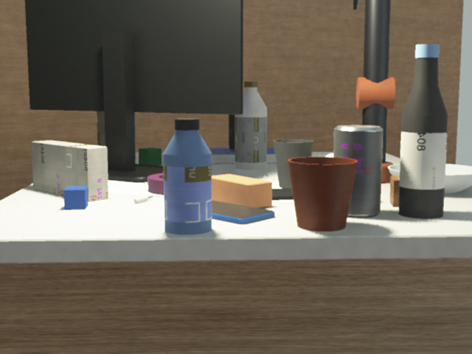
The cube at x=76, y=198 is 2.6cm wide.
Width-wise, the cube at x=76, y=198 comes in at 2.6cm.
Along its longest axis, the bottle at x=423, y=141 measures 18.5cm.
